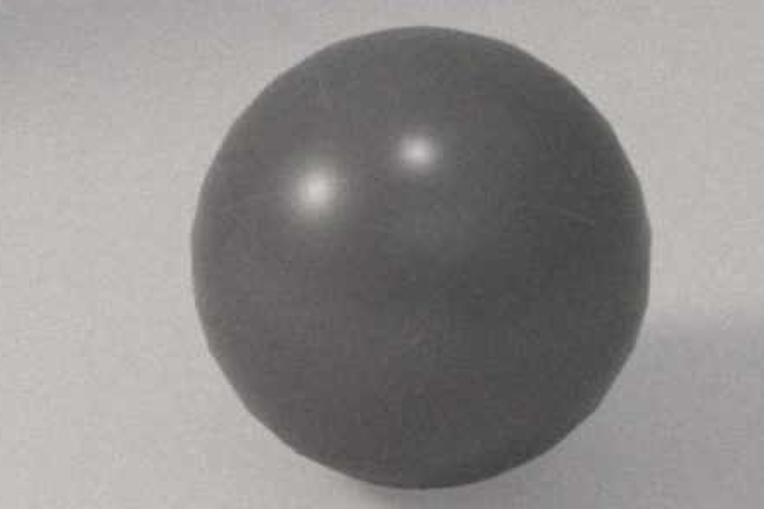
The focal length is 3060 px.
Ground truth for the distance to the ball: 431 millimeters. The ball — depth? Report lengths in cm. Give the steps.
Distance ~ 43.1 cm (as stated)
Answer: 43.1 cm
